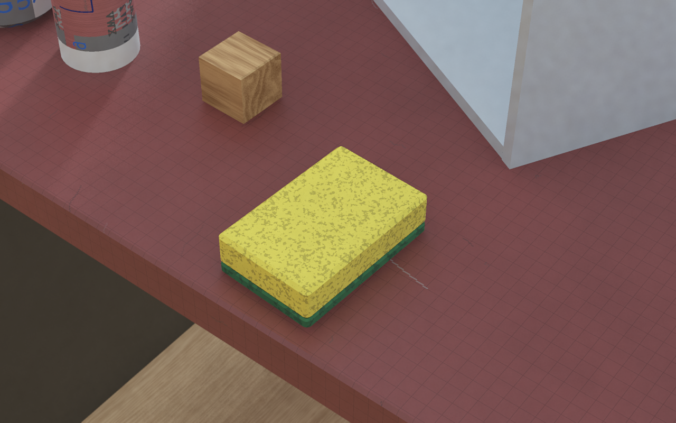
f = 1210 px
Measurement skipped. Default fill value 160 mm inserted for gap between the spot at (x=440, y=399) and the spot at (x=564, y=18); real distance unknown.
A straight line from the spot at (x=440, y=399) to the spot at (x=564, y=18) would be 196 mm long.
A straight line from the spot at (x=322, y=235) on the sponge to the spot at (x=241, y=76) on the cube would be 122 mm long.
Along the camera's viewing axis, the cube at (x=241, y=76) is 649 mm out.
